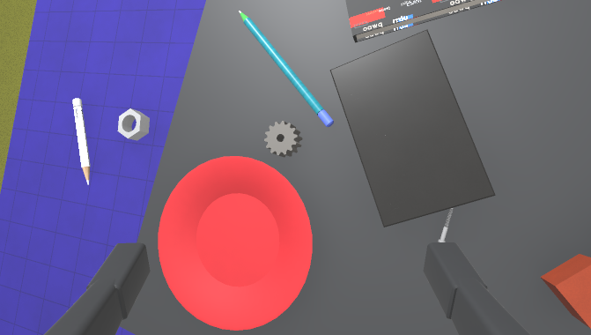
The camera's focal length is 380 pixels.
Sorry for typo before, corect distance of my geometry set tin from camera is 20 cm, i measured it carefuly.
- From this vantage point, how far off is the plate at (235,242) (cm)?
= 32.6
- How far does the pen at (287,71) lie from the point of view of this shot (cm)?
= 32.1
